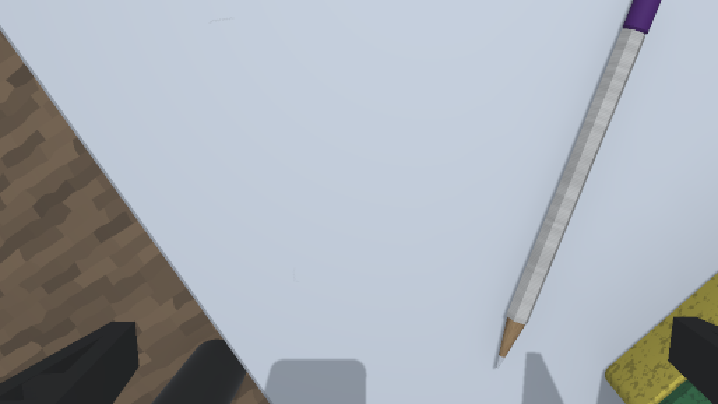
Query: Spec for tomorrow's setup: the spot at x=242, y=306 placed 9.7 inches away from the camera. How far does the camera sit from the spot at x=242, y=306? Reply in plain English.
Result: The camera sees the spot at x=242, y=306 at a depth of 8.2 inches.
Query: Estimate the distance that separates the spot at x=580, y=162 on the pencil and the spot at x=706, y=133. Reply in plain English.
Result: The straight-line distance between the spot at x=580, y=162 on the pencil and the spot at x=706, y=133 is 1.8 inches.
